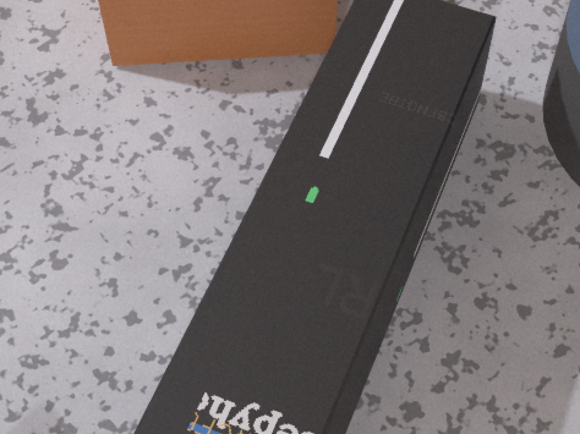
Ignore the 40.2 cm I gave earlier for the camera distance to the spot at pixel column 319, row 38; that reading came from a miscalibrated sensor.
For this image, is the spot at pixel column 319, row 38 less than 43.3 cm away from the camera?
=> Yes.
